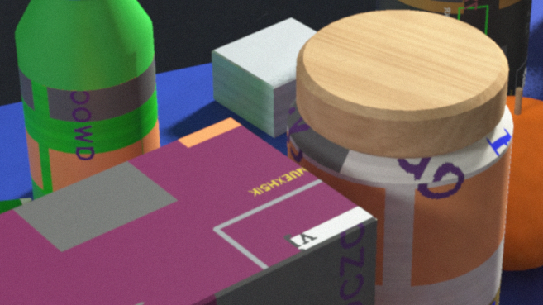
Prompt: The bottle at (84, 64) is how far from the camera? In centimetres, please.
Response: 59cm

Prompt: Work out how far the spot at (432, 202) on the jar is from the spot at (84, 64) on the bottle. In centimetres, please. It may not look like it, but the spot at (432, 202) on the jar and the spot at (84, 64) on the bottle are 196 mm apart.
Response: 19.6cm

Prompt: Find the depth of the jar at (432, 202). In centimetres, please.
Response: 43.5cm

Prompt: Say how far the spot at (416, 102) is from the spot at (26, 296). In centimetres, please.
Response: 11.8cm

